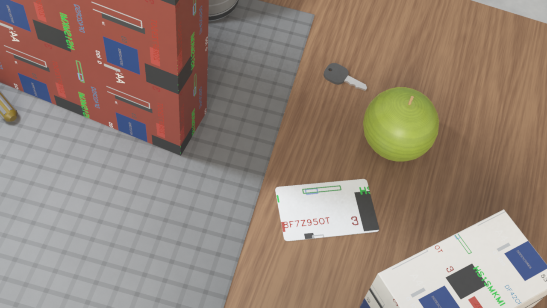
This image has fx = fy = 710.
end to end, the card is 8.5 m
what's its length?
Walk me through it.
8.5 m can't be right, so I'll go by the picture.
Depth ≈ 63.2 cm
Edge pixels: (279, 214), (372, 204)
Span in the image = √((372 - 279)² + (214 - 204)²) = 94 px
True span = depth × span in the image / focal length = 63.2 × 94 / 710 = 8.4 cm
